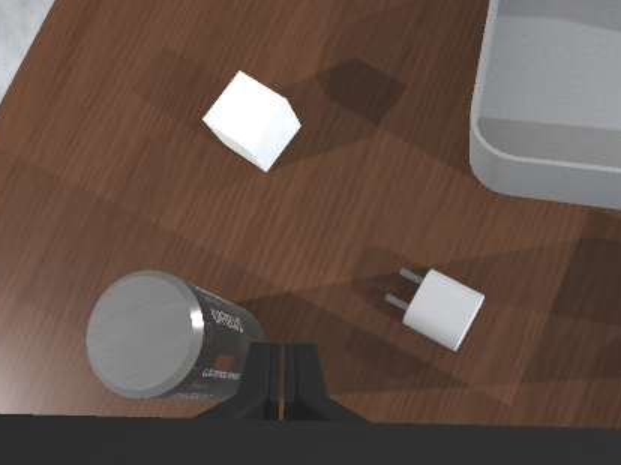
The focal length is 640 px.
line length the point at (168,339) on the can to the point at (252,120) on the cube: 17 cm
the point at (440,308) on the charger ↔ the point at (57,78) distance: 37 cm
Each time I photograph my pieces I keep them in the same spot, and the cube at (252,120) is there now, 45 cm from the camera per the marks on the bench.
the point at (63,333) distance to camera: 49 cm
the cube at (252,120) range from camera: 45 cm
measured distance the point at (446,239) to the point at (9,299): 35 cm
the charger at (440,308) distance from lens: 41 cm
